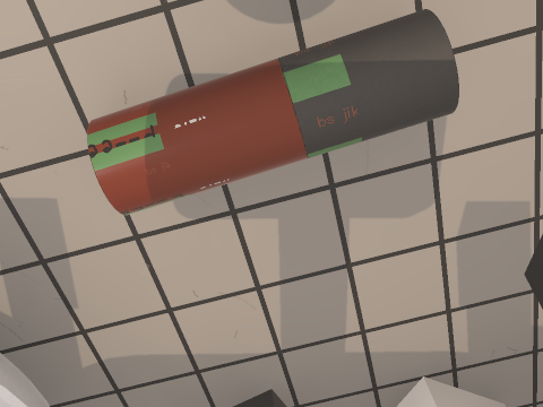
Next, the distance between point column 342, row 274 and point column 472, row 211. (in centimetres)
3.7 cm

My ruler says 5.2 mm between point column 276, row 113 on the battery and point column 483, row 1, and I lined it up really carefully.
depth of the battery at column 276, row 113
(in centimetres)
10 cm

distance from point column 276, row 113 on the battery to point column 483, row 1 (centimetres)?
5.2 mm can't be right. It looks like about 5.2 cm.

